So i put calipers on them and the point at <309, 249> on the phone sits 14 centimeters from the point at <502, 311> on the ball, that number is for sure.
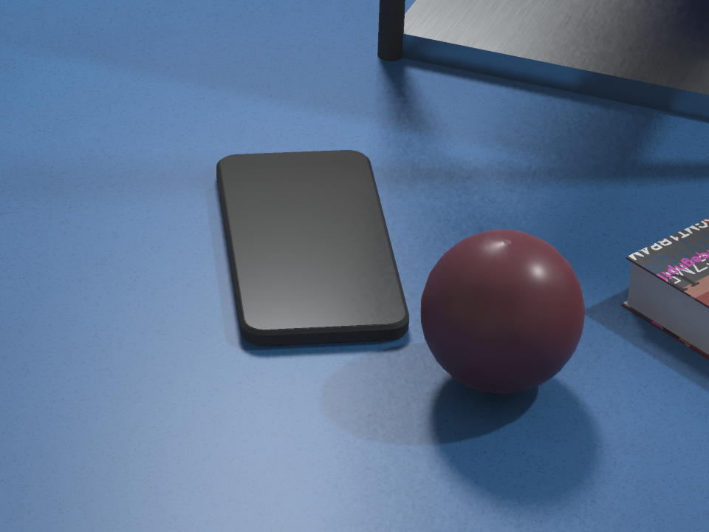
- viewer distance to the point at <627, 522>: 95.3 centimeters
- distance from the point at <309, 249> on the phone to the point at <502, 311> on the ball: 14 centimeters
